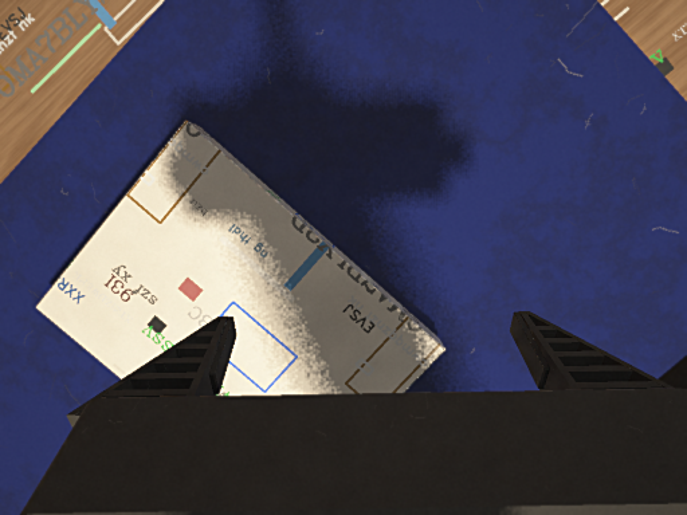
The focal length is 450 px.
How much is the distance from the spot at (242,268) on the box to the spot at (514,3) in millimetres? The Euclidean distance from the spot at (242,268) on the box to the spot at (514,3) measures 231 mm.
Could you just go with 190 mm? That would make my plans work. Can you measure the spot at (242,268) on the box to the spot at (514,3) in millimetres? The spot at (242,268) on the box and the spot at (514,3) are 231 mm apart.
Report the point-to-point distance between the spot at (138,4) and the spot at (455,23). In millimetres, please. From the spot at (138,4) to the spot at (455,23) it is 197 mm.
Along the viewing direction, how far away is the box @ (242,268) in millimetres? The box @ (242,268) is at a depth of 270 mm.
